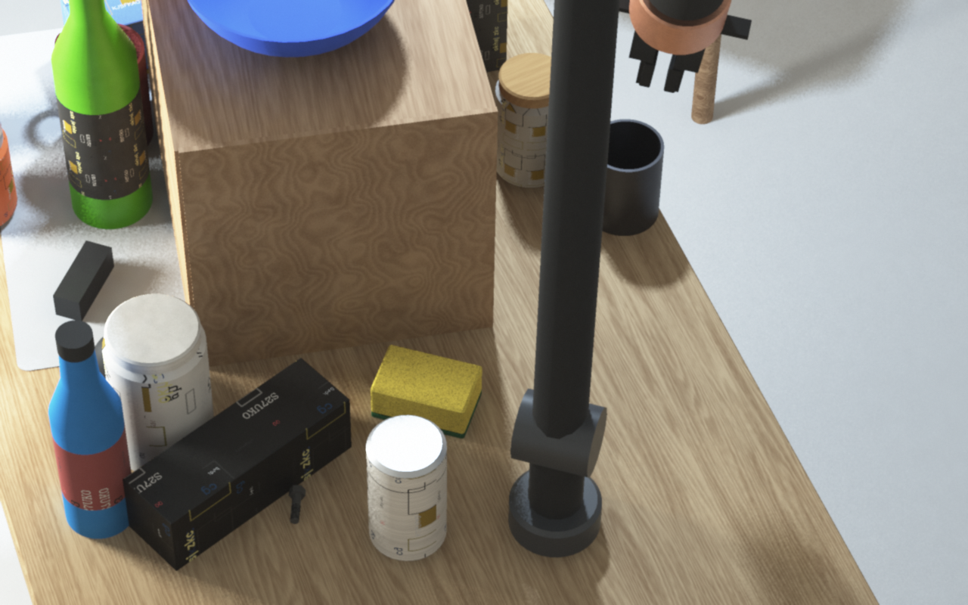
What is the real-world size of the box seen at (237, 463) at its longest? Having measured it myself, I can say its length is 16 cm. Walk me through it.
True size = 16.0 cm (your figure)
Answer: 16.0 cm
